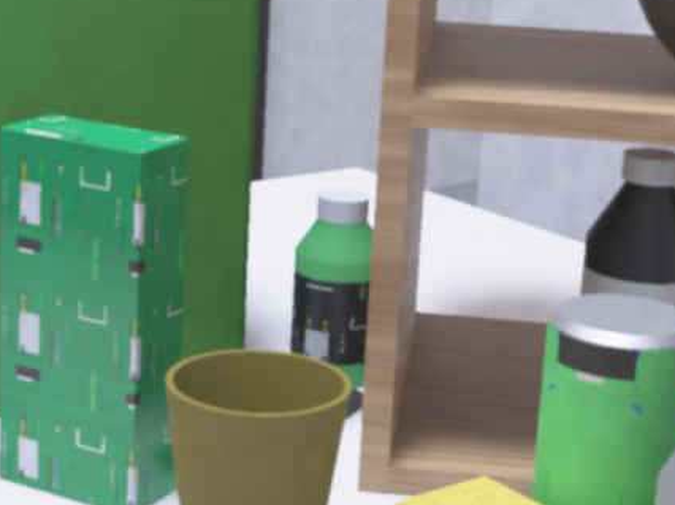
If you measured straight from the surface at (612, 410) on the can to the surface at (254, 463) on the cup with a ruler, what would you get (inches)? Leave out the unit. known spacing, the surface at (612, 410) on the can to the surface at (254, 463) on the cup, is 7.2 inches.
7.2
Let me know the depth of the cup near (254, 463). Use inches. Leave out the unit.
32.2
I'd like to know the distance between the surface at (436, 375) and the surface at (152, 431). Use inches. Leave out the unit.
10.2
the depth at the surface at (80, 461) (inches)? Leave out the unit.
37.3
